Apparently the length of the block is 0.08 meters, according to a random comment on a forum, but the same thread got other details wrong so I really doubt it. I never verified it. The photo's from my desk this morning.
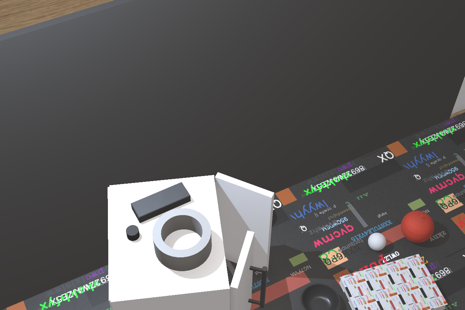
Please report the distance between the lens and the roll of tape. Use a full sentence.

The roll of tape sits 1.27 meters from the camera.

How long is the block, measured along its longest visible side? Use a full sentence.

The true length of the block, not its pixel size, is 0.11 meters.

